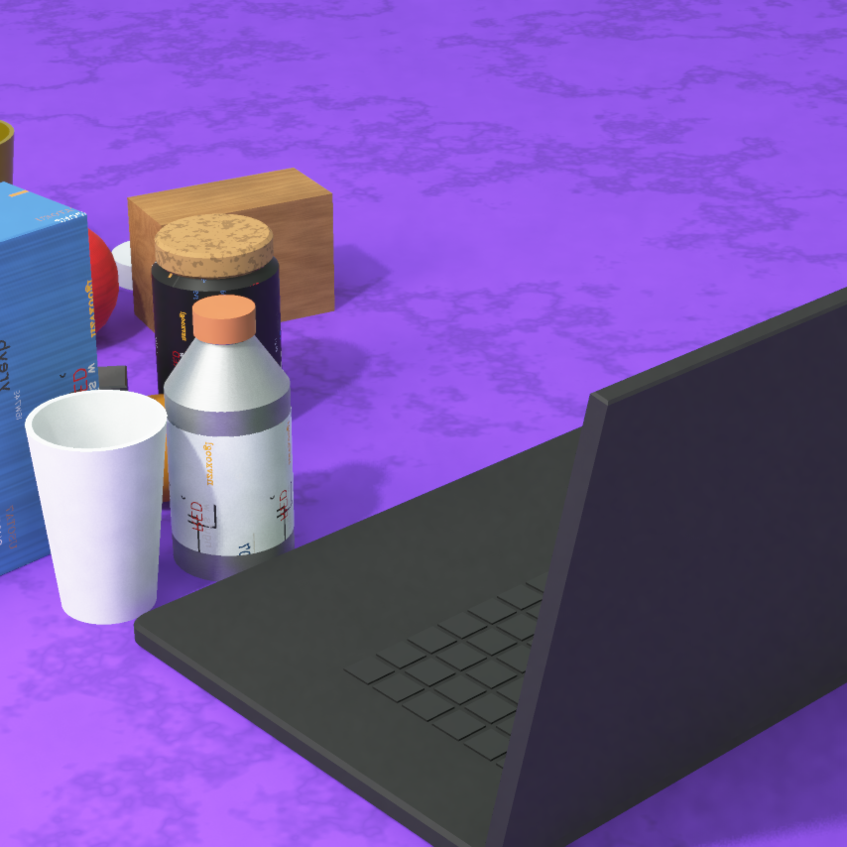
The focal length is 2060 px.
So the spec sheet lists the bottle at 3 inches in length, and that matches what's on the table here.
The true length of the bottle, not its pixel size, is 3 inches.
